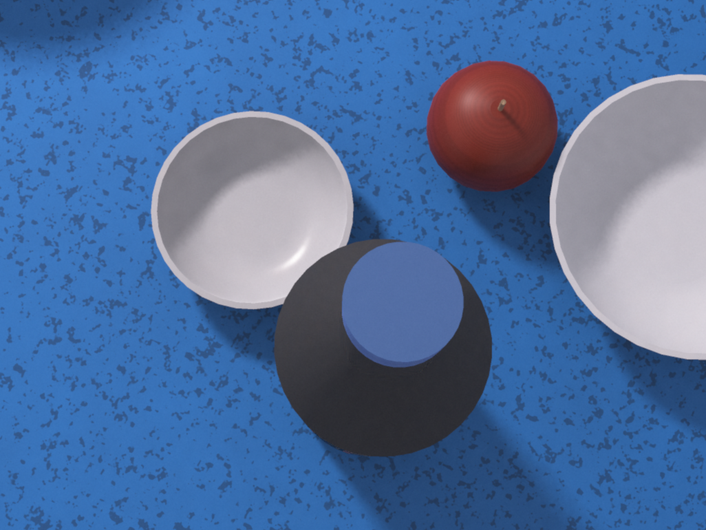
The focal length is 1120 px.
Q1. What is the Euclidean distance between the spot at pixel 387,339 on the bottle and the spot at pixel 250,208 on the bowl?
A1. 318 millimeters

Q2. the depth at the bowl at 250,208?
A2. 584 millimeters

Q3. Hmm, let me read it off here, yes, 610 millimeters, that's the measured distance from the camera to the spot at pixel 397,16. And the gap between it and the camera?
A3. 610 millimeters

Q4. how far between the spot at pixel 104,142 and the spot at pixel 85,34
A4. 62 millimeters

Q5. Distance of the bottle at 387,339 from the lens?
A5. 277 millimeters

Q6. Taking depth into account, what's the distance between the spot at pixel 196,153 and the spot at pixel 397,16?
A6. 134 millimeters

